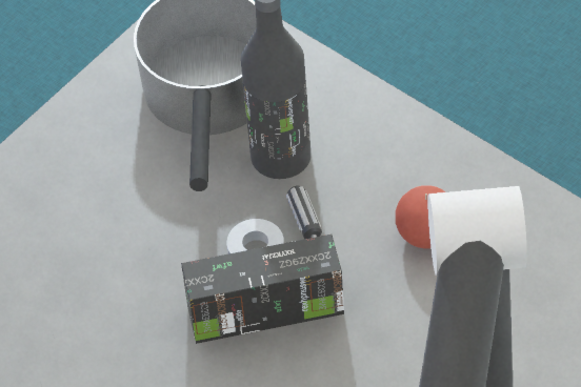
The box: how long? Approximately 0.18 m
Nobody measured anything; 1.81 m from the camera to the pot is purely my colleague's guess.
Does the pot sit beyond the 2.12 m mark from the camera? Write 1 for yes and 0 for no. 1
